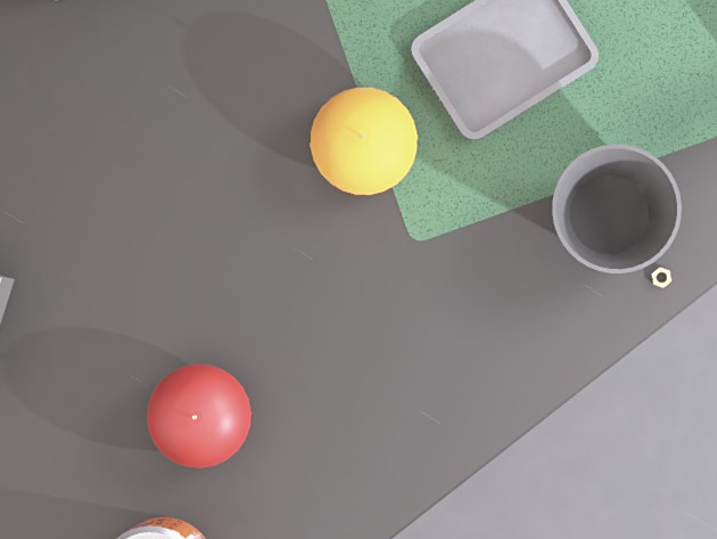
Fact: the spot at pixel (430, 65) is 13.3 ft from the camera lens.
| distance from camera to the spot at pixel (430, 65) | 13.3 ft. |
